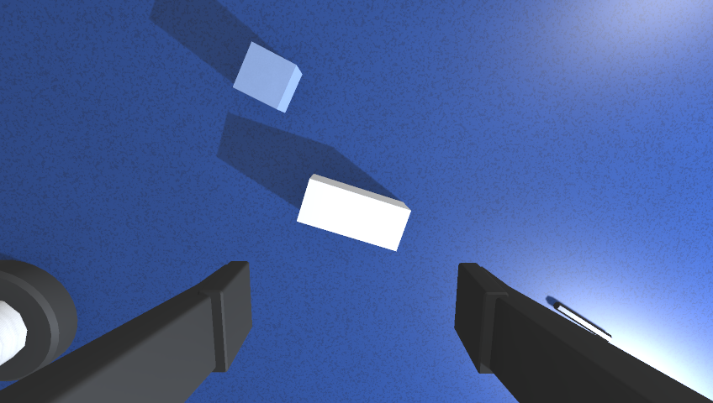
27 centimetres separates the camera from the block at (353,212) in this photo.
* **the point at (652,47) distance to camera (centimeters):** 29.1
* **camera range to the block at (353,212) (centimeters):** 27
